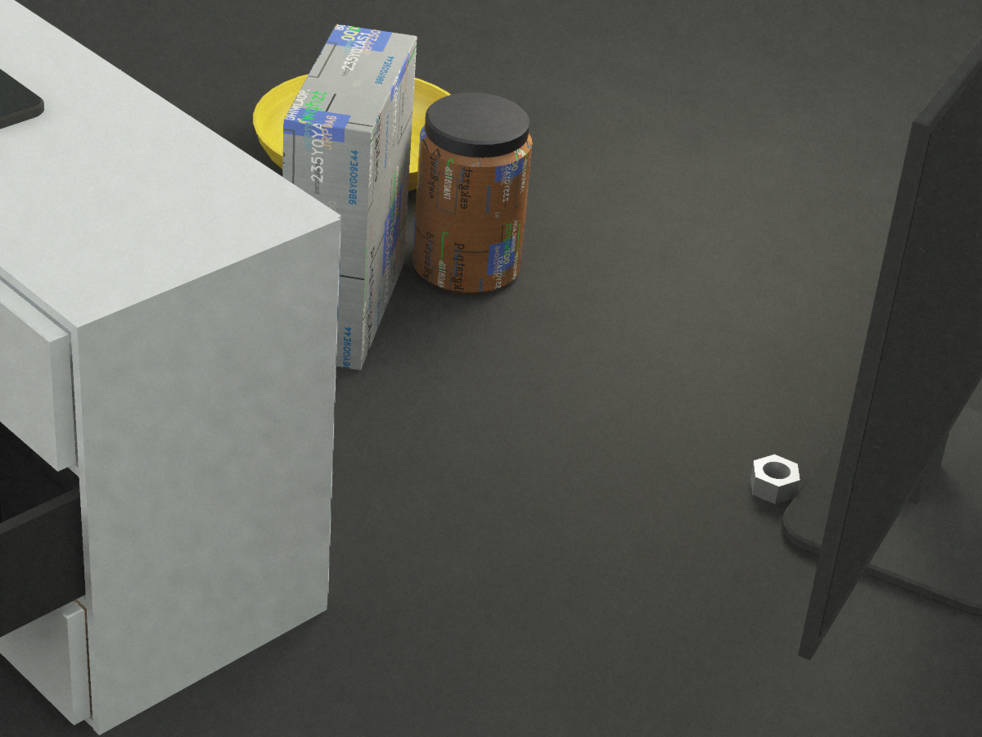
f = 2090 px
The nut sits 4.9 feet from the camera.
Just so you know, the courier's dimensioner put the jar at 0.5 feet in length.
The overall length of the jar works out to 0.5 feet.
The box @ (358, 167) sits 4.6 feet from the camera.
